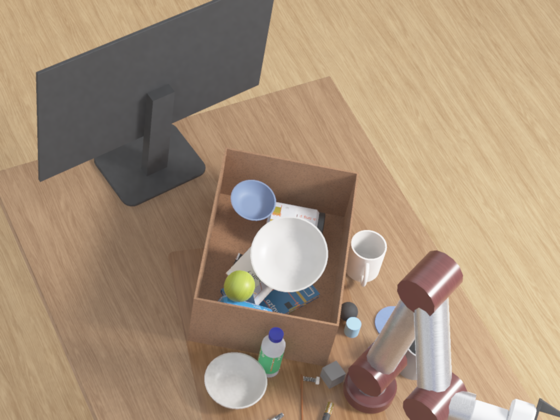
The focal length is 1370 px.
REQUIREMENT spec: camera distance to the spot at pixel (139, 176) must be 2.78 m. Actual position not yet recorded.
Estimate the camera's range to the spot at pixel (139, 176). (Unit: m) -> Looks like 3.14 m.
